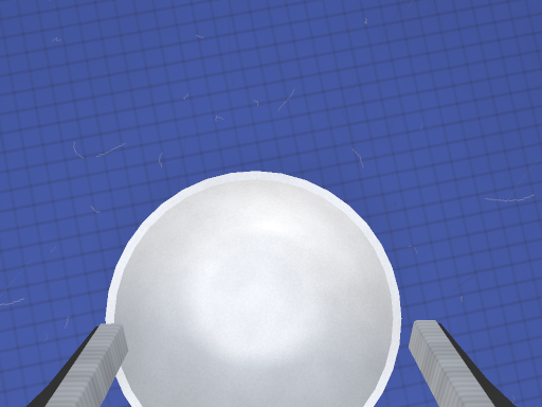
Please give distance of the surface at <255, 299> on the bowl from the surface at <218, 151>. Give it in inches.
Around 2.7 inches.
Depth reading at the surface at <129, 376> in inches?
Around 4.3 inches.
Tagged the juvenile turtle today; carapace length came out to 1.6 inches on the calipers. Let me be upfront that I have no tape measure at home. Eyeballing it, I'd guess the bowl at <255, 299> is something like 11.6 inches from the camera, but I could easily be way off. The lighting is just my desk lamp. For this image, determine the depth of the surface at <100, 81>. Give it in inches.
Around 5.7 inches.
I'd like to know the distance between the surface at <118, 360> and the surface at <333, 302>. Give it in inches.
Around 3.3 inches.
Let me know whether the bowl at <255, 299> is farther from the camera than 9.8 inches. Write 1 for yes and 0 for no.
0
